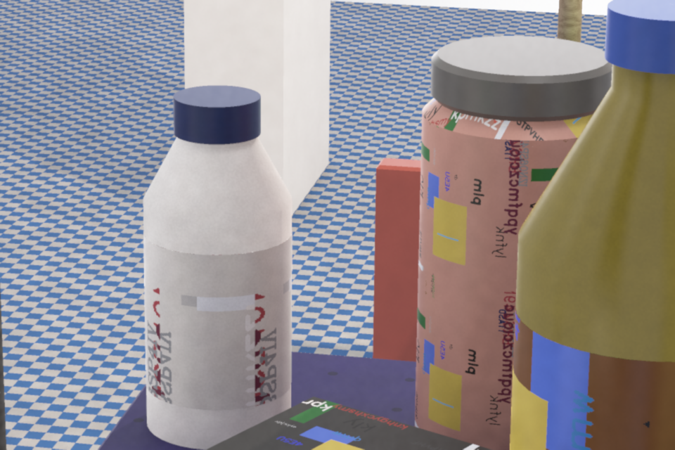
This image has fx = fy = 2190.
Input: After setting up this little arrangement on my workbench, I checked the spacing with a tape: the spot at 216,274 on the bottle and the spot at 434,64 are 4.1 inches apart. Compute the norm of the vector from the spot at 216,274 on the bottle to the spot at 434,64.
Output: 4.1 inches
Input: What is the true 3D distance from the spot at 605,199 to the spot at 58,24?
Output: 179 inches
